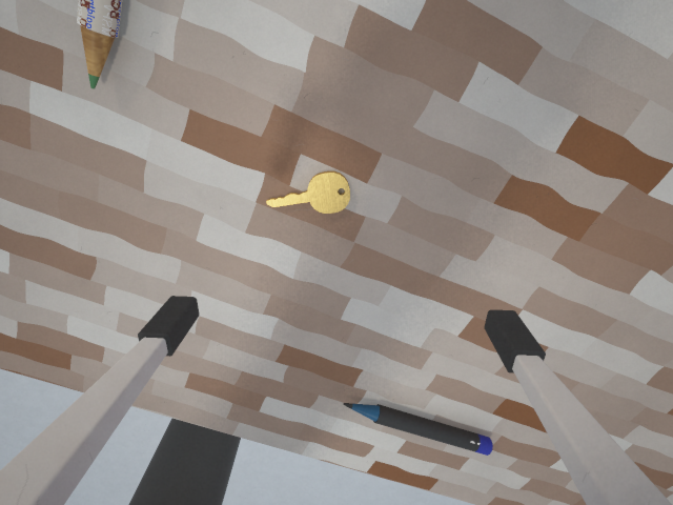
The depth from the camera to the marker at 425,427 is 27.2 cm.
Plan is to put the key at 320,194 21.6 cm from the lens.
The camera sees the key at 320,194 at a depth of 19.8 cm.
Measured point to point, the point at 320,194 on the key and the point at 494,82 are 10.2 cm apart.
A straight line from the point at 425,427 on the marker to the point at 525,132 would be 21.5 cm long.
